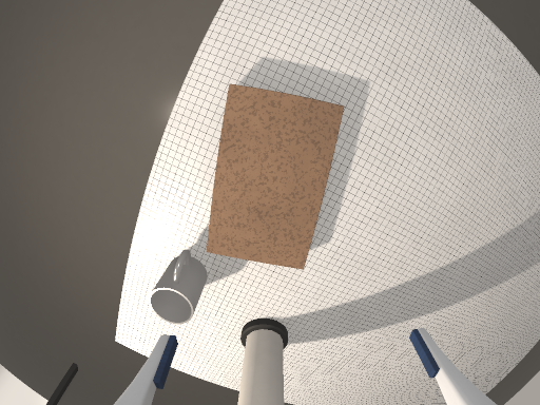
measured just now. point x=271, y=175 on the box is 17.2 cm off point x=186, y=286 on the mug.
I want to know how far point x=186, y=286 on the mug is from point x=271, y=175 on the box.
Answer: 17.2 cm
